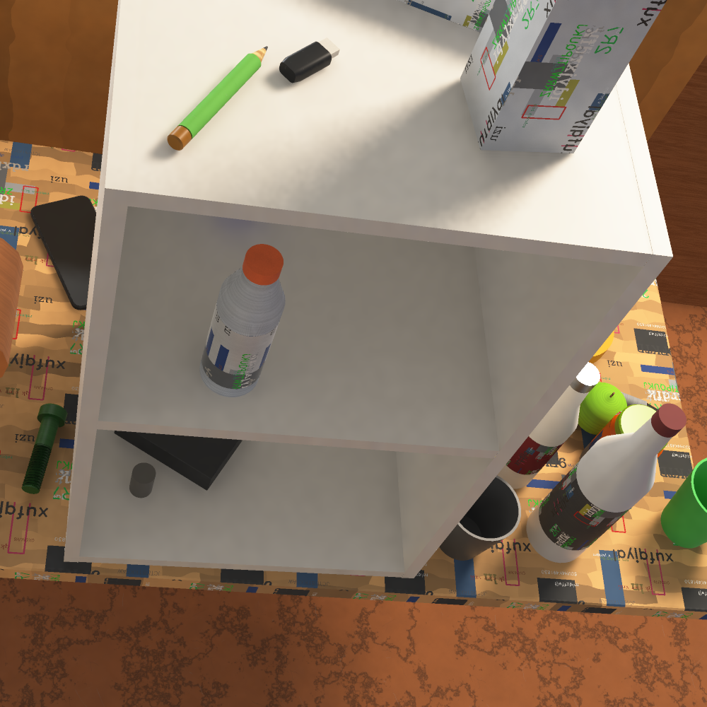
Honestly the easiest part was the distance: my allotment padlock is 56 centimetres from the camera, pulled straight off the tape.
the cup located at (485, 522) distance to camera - 138 centimetres
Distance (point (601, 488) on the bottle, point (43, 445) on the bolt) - 61 centimetres
